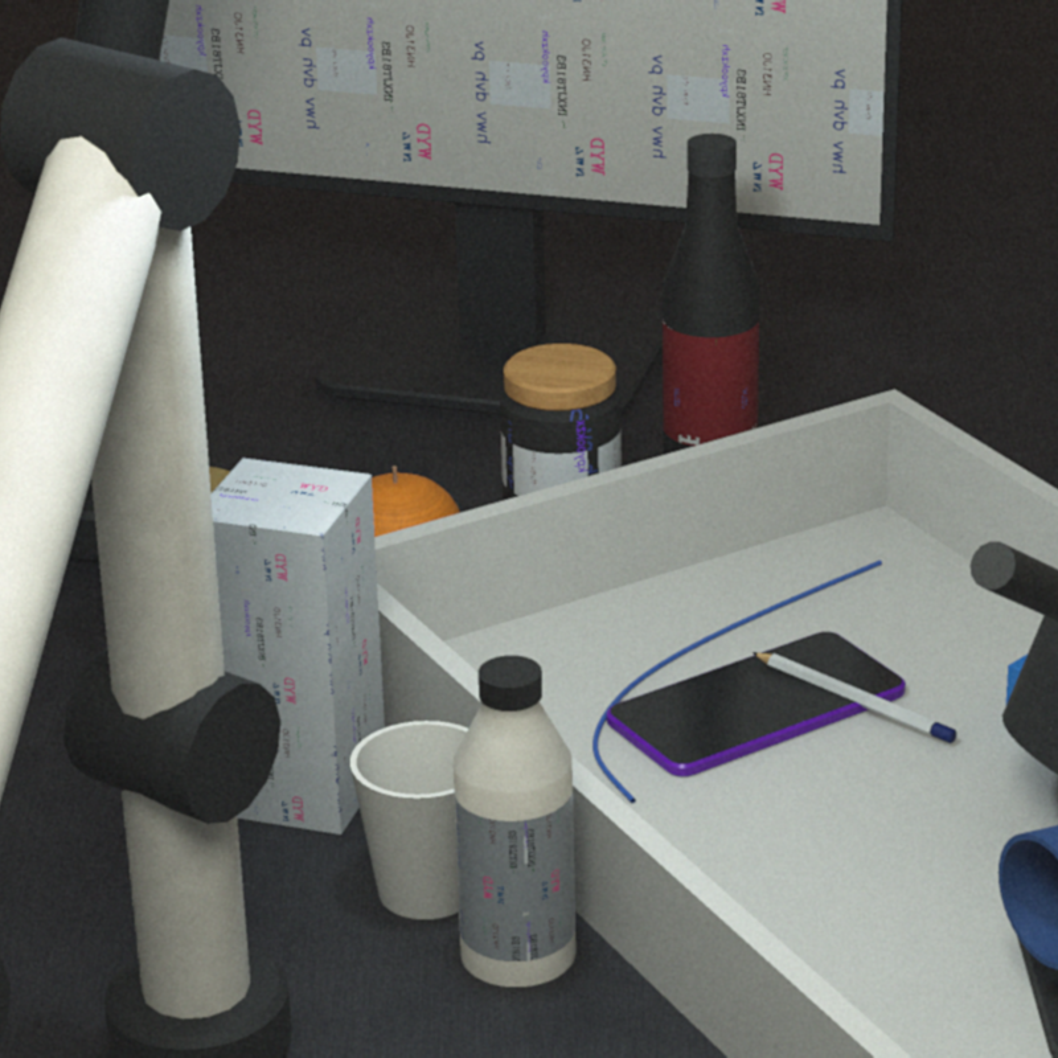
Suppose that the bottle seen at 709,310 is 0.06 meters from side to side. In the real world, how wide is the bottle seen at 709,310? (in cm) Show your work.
Physical span = 6.0 cm, as given
So the width is 6.0 cm.
